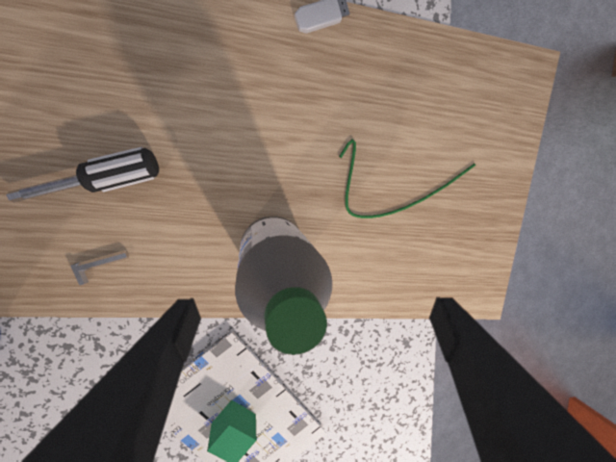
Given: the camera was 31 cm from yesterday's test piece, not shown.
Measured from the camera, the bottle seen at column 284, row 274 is 16.3 cm away.
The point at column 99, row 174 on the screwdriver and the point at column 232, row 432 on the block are 25.9 cm apart.
